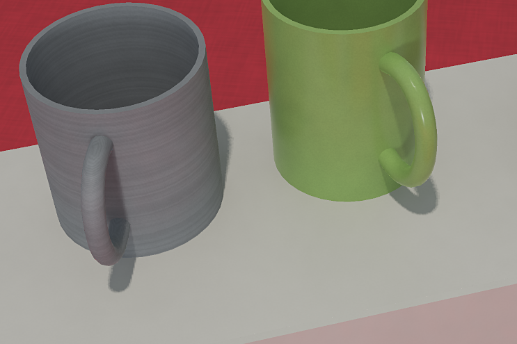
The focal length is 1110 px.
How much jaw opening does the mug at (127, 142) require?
~0.081 m
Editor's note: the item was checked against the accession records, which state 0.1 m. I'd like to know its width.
0.1 m
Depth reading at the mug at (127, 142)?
~0.592 m
